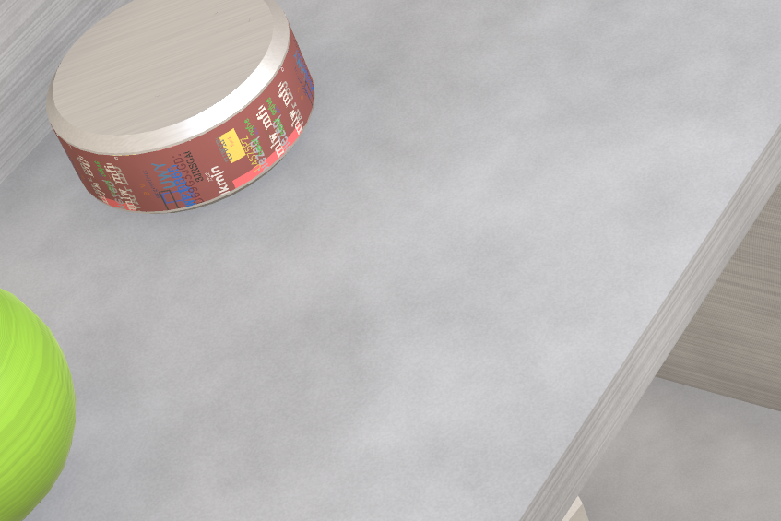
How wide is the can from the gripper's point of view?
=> roughly 0.083 m
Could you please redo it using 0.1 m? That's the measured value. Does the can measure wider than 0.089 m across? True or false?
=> true
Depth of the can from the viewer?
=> That's 0.782 m.
